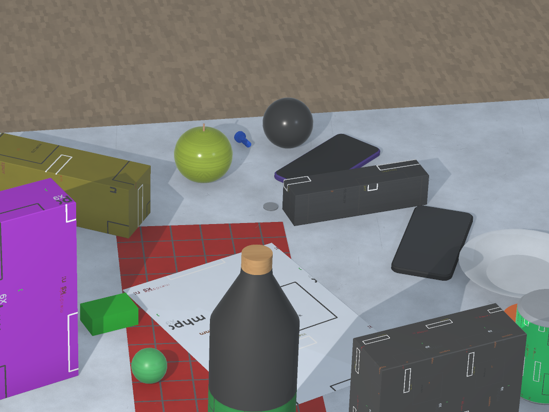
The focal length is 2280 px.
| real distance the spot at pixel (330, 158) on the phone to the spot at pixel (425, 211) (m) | 0.17 |
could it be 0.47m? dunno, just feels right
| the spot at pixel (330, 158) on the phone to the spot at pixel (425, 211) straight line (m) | 0.17 |
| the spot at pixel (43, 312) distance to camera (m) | 2.48 |
